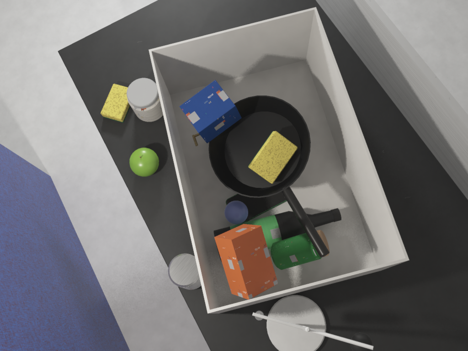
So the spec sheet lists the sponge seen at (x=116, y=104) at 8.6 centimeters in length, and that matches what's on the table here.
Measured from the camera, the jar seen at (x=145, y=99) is 99.6 centimeters away.
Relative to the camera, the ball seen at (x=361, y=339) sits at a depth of 71.2 centimeters.
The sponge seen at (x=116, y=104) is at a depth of 106.4 centimeters.
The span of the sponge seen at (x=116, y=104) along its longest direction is 8.6 centimeters.
